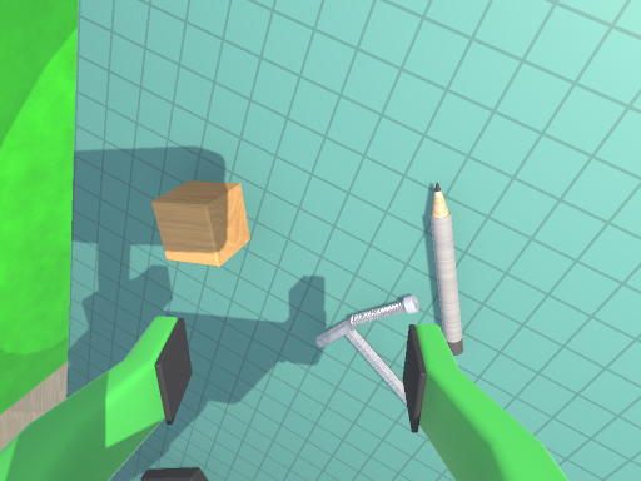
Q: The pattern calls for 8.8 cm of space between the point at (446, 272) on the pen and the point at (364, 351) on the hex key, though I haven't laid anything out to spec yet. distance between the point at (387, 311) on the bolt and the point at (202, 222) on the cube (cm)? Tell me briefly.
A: Around 10.9 cm, point to point.
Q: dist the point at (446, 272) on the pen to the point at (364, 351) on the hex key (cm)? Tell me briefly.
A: Close to 7.5 cm.
